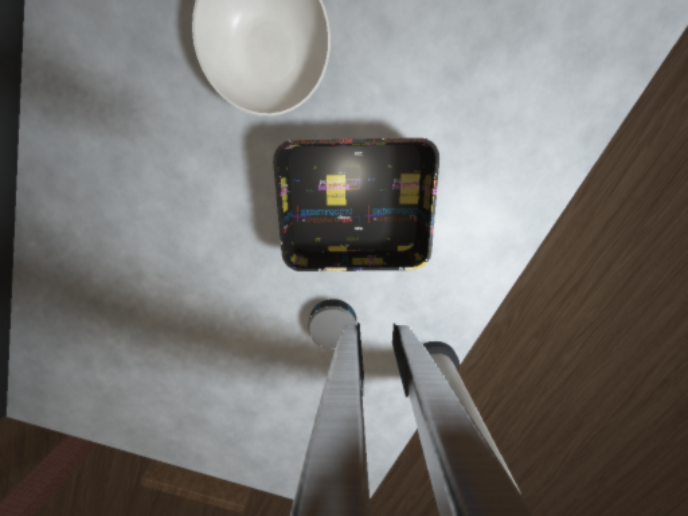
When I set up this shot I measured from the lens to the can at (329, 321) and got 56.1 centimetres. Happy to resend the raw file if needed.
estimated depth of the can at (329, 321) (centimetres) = 56.1
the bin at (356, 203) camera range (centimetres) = 52.3
